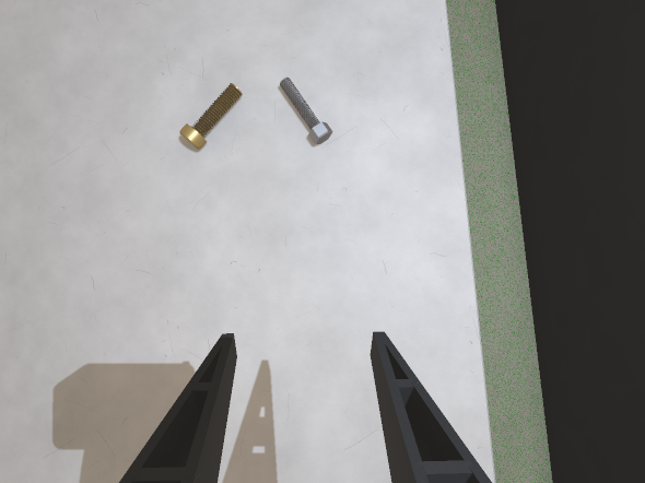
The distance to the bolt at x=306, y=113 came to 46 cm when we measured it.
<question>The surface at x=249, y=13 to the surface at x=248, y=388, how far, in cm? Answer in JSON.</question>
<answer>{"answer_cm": 50.2}</answer>
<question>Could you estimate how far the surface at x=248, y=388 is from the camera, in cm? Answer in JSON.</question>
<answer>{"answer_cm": 44.8}</answer>
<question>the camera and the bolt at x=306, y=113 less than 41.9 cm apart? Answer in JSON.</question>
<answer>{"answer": false}</answer>
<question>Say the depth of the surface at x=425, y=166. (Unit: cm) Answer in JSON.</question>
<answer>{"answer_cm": 46.7}</answer>
